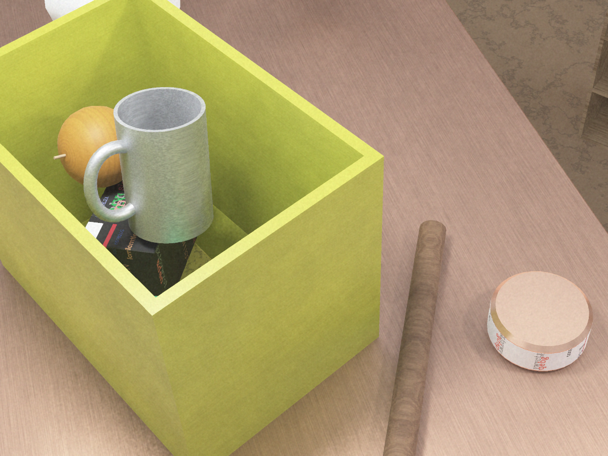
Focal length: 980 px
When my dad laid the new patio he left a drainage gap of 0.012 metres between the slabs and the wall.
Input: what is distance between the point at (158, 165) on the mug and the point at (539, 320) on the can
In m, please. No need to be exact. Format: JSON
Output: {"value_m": 0.34}
